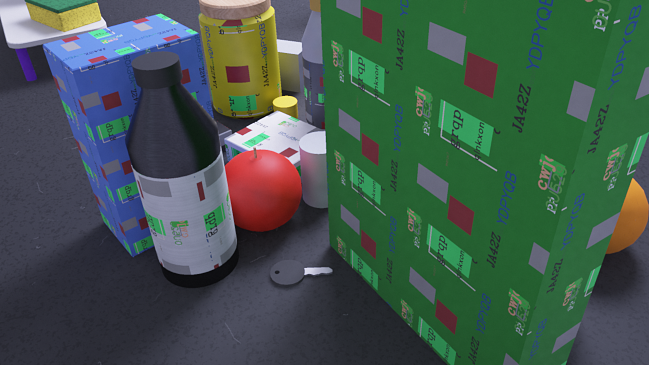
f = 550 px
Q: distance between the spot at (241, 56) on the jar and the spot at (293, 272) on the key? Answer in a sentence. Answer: A string stretched from the spot at (241, 56) on the jar to the spot at (293, 272) on the key would measure 272mm.
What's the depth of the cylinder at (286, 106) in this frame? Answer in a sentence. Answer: The cylinder at (286, 106) sits 628mm from the camera.
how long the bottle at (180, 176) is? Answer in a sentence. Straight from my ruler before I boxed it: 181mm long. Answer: The longest visible dimension of the bottle at (180, 176) is 181mm.
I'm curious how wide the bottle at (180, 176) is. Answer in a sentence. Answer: In reality, the bottle at (180, 176) is 61mm wide.
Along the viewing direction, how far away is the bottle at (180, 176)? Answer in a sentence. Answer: Measured from the camera, the bottle at (180, 176) is 369mm away.
